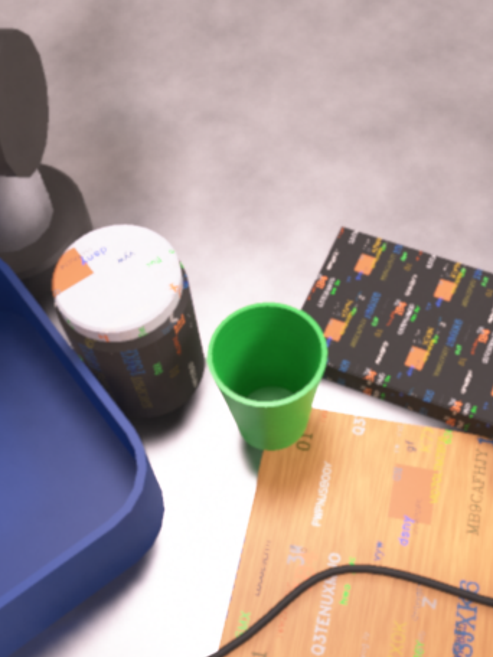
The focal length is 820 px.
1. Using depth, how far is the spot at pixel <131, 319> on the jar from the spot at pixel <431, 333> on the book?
22.5 centimeters
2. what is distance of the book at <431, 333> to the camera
59.4 centimeters
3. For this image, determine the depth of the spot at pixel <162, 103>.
76.5 centimeters
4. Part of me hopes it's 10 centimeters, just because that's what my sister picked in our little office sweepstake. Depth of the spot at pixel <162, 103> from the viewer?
76.5 centimeters
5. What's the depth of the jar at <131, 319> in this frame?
49.9 centimeters
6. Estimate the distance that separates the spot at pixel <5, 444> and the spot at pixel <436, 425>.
31.4 centimeters
